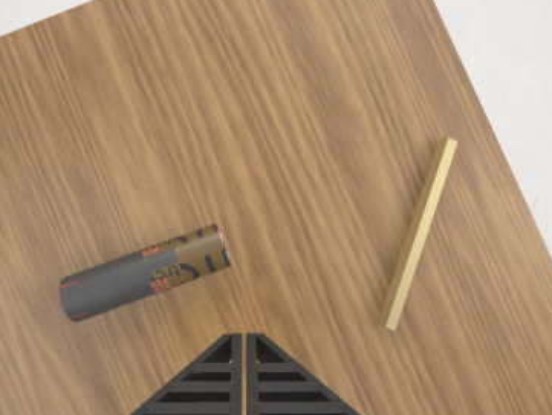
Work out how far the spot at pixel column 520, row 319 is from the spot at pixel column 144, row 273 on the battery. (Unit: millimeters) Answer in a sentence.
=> They're about 125 mm apart.
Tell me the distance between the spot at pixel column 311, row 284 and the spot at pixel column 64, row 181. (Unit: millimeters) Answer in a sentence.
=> I'd say 87 mm.
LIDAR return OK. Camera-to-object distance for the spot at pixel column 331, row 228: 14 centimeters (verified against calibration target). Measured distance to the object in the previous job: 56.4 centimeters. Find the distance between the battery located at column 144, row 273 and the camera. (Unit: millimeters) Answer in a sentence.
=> That's 118 mm.
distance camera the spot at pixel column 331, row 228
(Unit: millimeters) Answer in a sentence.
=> It's 140 mm, as stated.
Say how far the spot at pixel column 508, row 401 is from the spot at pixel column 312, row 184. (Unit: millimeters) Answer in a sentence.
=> It comes to 96 mm.
